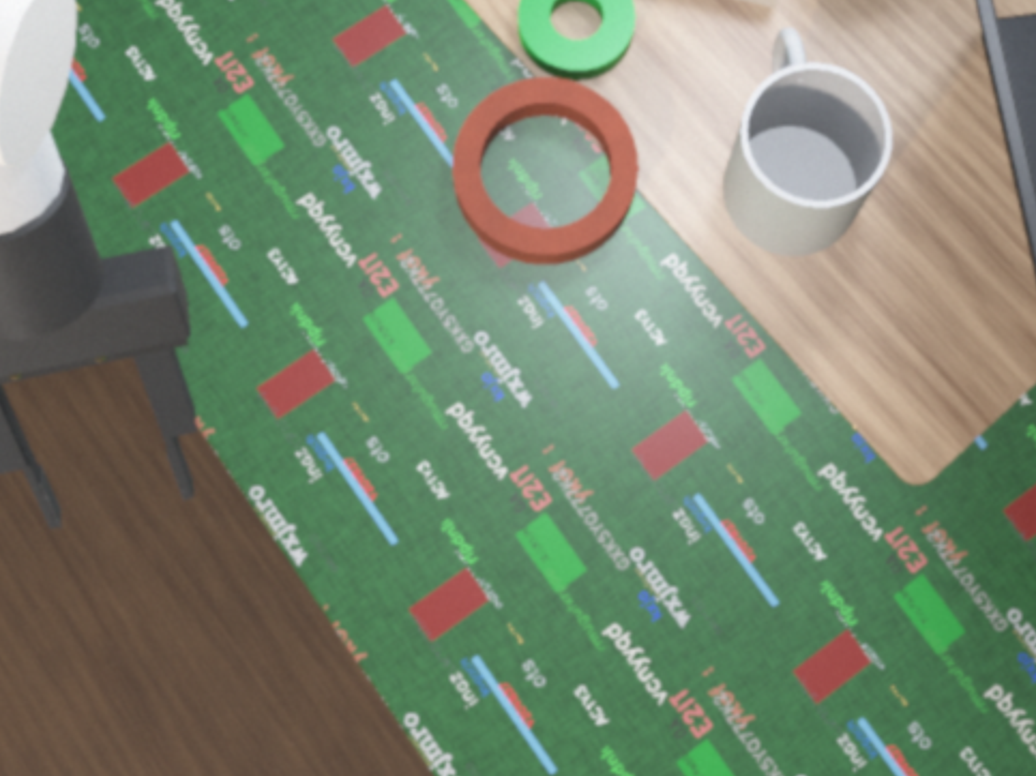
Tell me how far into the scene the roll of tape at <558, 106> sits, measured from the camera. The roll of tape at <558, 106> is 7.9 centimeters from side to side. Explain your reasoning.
Physical size: about 7.9 cm (as stated)
Edge pixels: (453, 171), (638, 171)
Size in the image = 638 - 453 = 185 px
Focal length: about 1960 px
Depth = focal length * physical size / size in the image = 1960 * 7.9 / 185 = 83.7 cm
